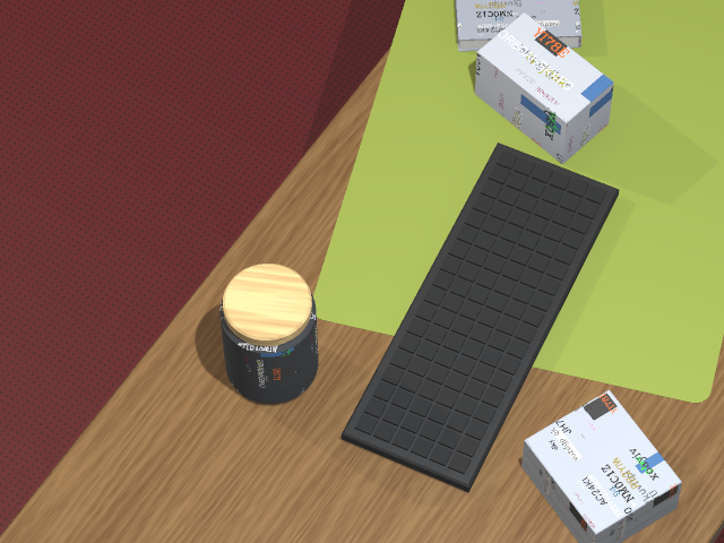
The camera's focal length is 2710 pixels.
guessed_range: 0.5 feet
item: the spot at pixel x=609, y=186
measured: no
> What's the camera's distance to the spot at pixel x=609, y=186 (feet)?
8.7
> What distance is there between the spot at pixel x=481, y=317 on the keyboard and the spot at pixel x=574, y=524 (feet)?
0.8
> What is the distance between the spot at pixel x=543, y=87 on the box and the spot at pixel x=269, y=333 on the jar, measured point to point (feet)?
1.3
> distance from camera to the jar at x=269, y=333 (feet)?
8
